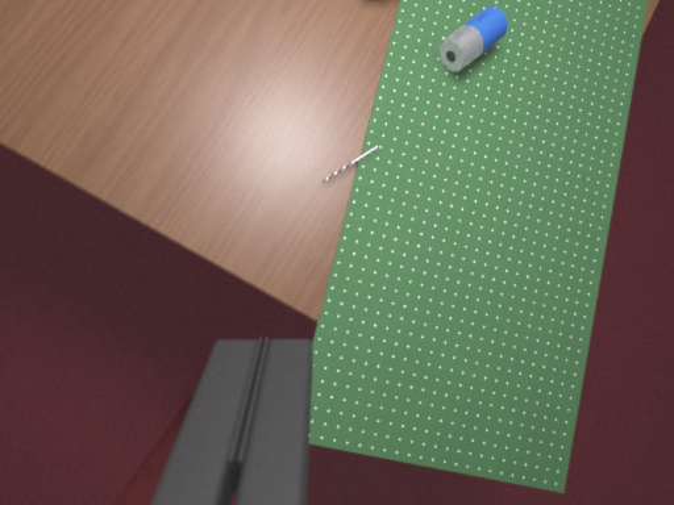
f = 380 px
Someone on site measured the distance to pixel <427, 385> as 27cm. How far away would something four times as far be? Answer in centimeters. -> 108 cm.
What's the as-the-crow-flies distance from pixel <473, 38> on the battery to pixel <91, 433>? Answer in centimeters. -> 91.4 cm.
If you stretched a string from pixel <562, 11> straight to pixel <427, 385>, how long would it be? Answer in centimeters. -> 31.9 cm.
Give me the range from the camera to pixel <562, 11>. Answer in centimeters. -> 31.3 cm.
